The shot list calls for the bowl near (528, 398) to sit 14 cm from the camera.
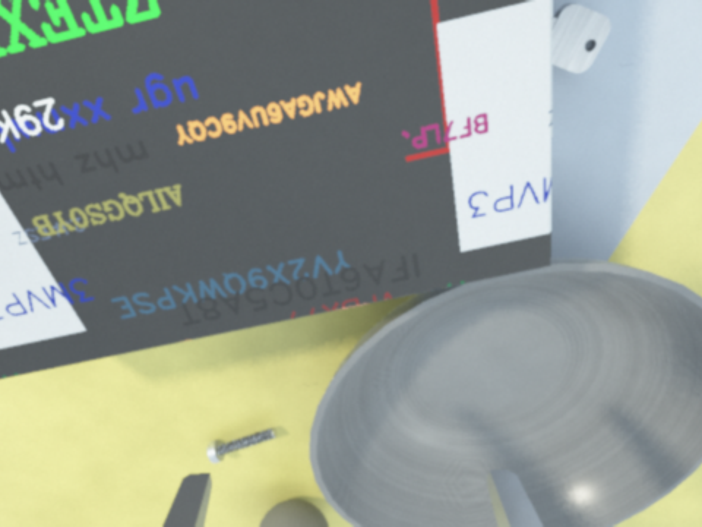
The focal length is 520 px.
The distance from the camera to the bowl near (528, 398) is 26.9 cm.
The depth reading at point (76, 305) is 13.5 cm.
